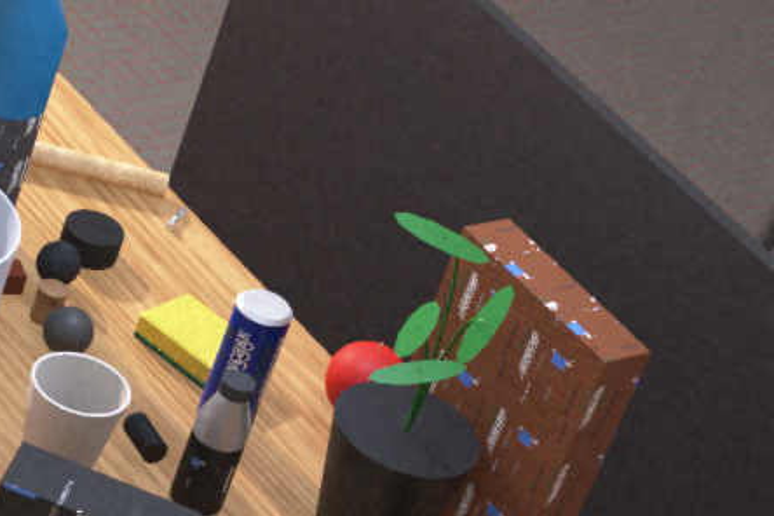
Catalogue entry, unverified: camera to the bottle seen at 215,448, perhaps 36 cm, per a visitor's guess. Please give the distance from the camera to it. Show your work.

Real size: about 4.8 cm
Edges: (188, 436), (241, 456)
Size in pixels = sqrt((241 - 188)^2 + (456 - 436)^2) = 57 px
Focal length: about 3530 px
Depth = focal length * real size / size in pixels = 3530 * 4.8 / 57 = 297.3 cm
